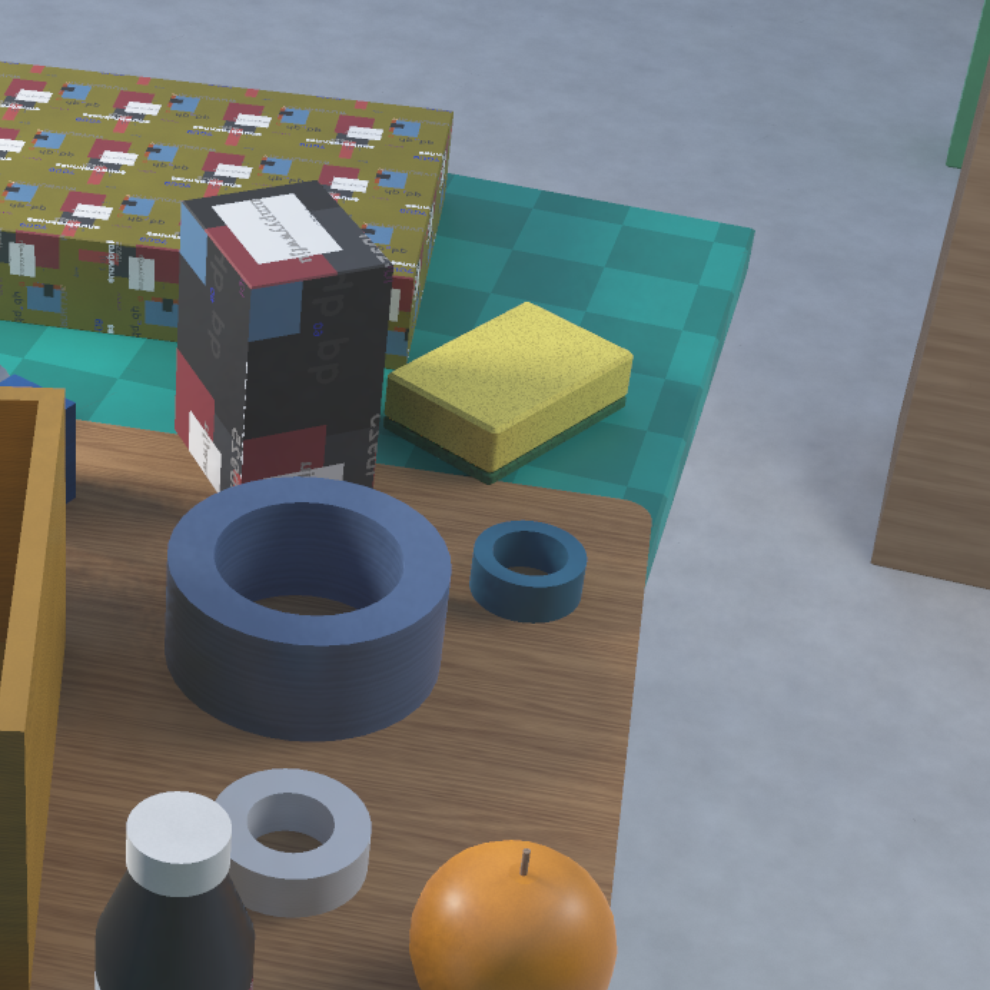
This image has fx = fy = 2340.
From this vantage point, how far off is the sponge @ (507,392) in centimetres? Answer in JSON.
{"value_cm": 106.4}
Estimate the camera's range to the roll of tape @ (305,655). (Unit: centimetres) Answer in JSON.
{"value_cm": 88.7}
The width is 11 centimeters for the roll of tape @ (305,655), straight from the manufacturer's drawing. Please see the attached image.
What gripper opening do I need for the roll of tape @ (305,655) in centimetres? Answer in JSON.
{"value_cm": 11}
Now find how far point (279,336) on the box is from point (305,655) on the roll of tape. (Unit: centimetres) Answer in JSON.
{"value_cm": 15.9}
